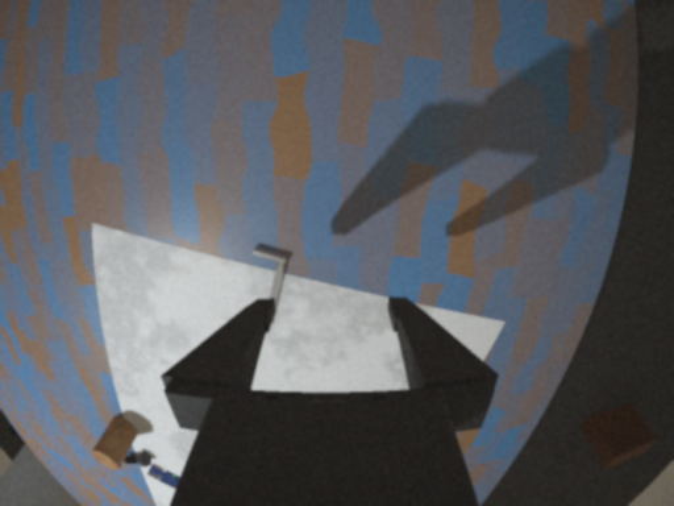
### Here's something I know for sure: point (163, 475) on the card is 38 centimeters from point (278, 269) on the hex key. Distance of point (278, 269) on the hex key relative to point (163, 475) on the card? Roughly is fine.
38 centimeters

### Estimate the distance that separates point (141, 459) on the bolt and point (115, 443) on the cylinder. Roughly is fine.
7 centimeters

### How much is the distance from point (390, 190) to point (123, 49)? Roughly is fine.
20 centimeters

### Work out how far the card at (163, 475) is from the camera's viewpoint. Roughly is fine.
34 centimeters

